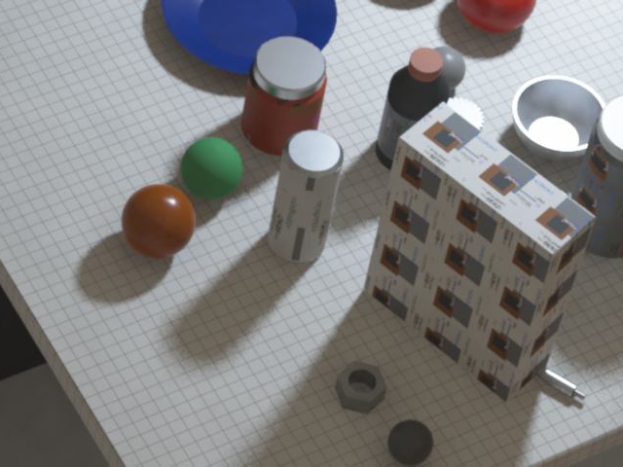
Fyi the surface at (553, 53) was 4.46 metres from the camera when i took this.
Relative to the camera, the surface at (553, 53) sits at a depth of 4.46 metres.
